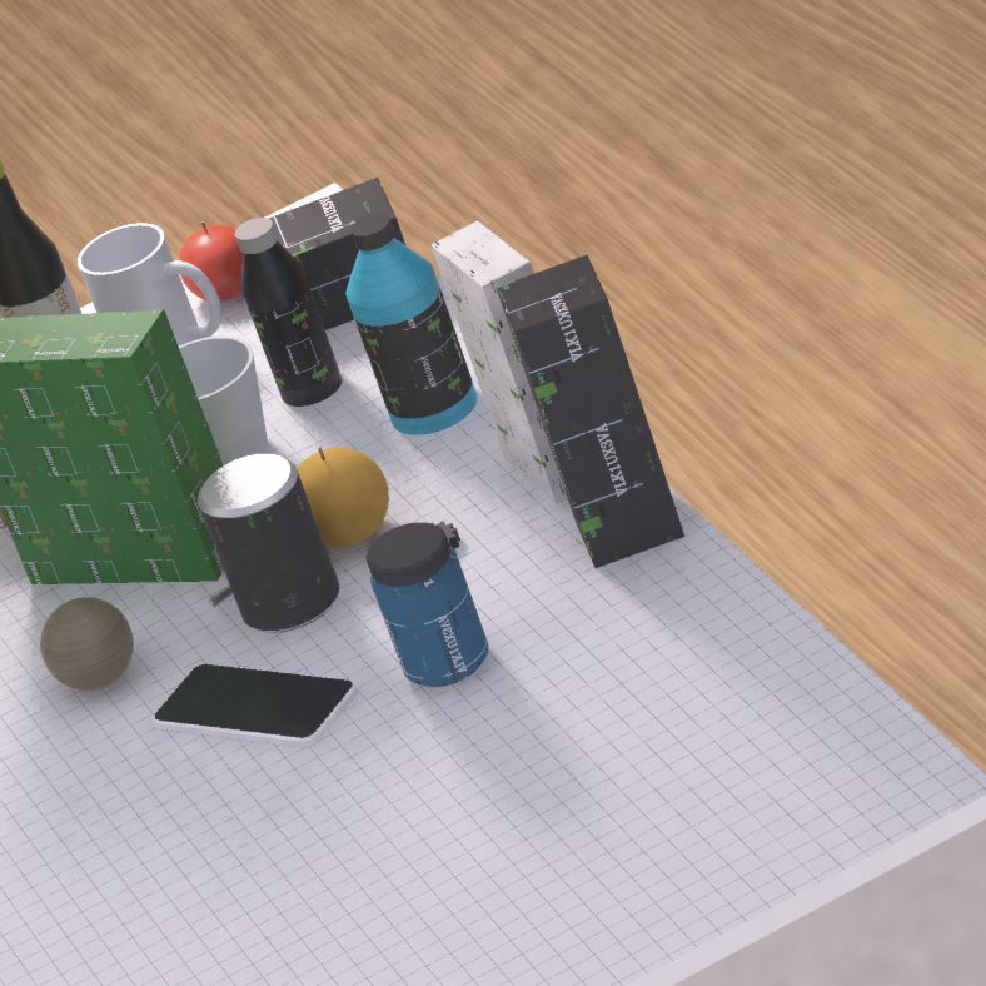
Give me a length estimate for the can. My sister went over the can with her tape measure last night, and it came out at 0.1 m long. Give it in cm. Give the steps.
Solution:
Actual span = 10.0 cm (given)
So the length is 10.0 cm.
